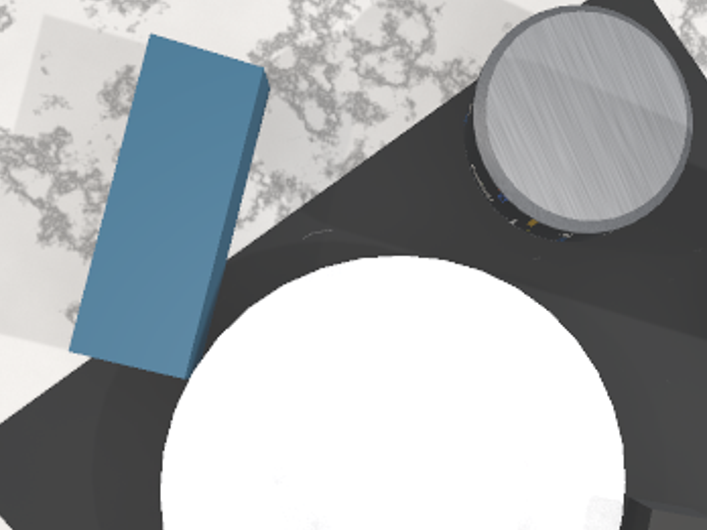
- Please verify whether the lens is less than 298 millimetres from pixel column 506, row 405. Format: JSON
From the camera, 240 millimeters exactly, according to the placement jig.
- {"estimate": true}
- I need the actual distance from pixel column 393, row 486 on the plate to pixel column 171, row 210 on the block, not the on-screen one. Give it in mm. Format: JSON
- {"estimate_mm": 95}
